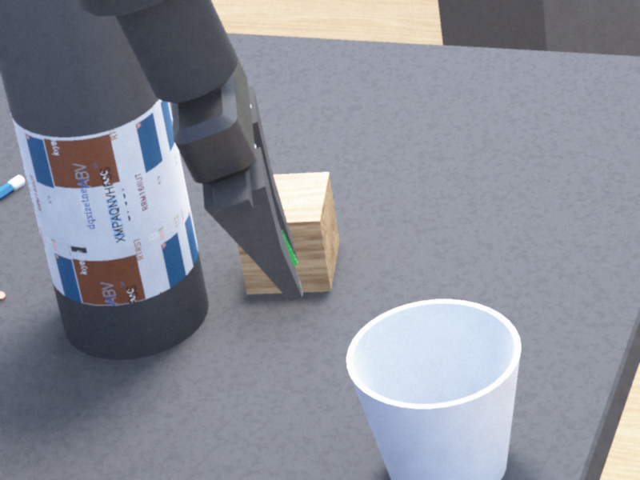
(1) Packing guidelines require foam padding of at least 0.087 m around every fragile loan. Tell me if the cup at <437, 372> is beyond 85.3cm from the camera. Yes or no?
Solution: yes
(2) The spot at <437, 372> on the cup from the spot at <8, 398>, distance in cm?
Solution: 26cm
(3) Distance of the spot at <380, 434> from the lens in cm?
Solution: 112.5cm
